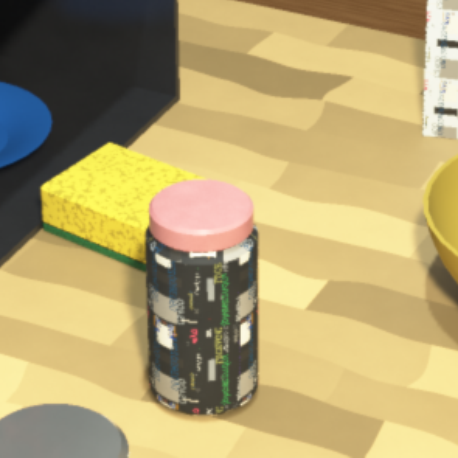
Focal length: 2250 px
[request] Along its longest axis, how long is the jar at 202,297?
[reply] 0.14 m
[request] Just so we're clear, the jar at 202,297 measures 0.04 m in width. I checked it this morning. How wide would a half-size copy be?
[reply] 0.02 m
